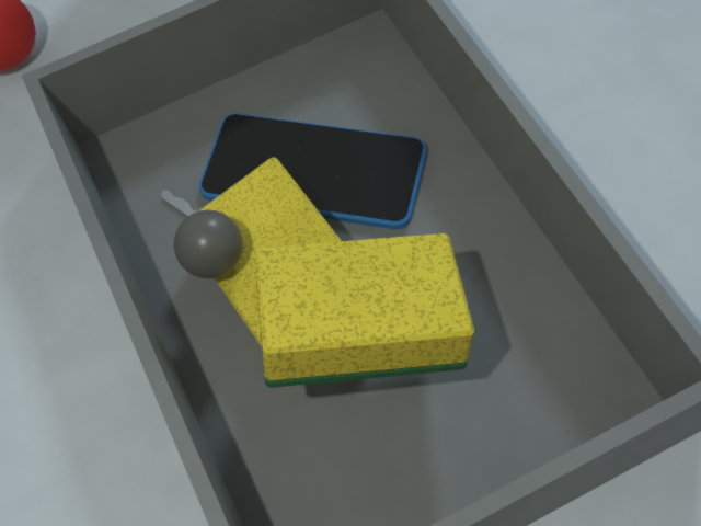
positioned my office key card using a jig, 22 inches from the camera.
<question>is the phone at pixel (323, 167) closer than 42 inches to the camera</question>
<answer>yes</answer>
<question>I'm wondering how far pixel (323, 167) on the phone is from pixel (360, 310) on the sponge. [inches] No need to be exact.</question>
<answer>7</answer>
